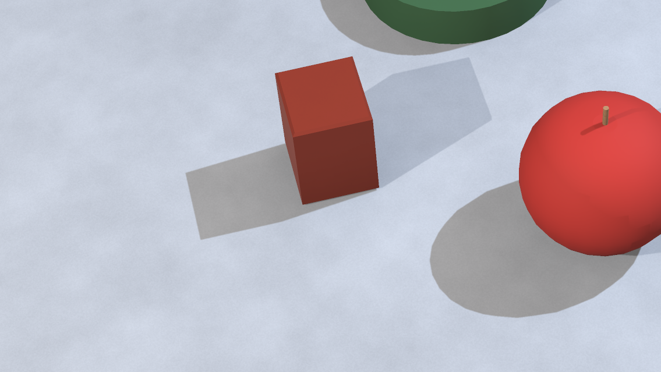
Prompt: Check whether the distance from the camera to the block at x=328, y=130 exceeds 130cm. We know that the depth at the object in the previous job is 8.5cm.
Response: No

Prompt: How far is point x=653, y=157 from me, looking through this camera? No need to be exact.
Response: 81cm

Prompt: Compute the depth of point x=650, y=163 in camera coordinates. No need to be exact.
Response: 81cm

